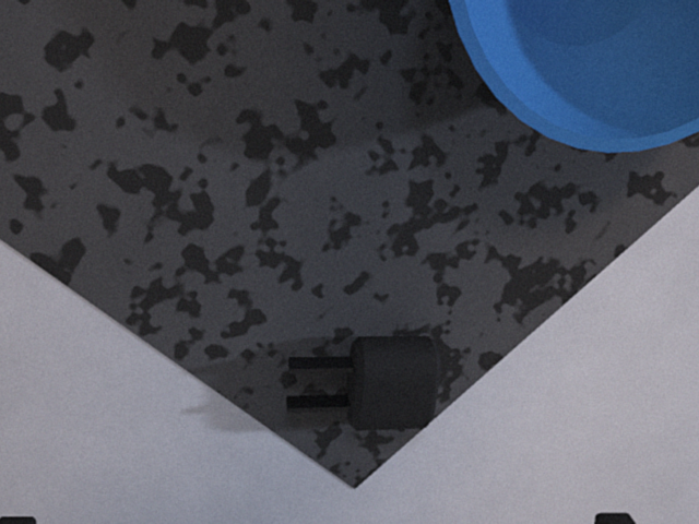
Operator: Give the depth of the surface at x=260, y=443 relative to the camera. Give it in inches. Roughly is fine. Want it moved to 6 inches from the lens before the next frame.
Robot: 7 inches
